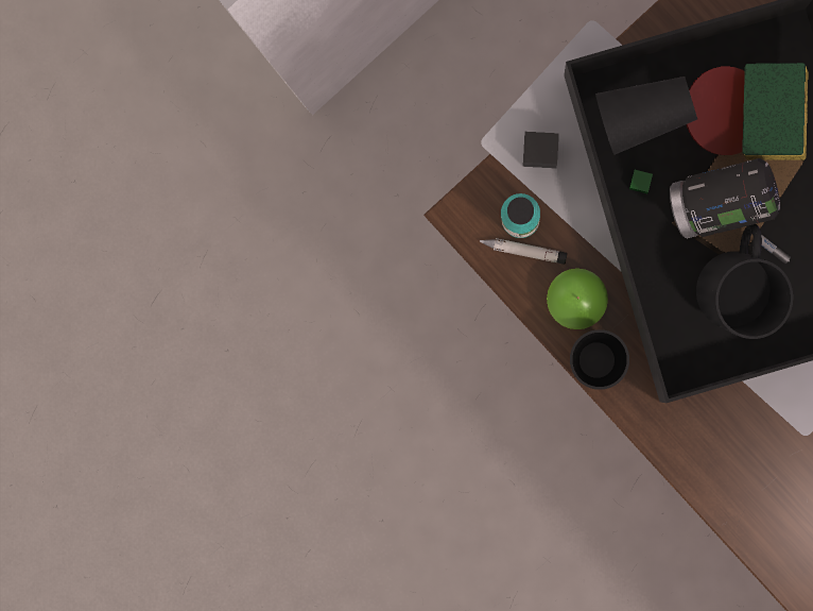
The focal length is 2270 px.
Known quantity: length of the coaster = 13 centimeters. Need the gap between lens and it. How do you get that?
Actual size ≈ 13.0 cm (as stated)
Endpoints: (713, 152), (716, 68)
Size in pixels = √((716 − 713)² + (152 − 68)²) = 84 px
Depth = focal length × actual size / size in pixels = 2270 × 13.0 / 84 = 351.3 cm
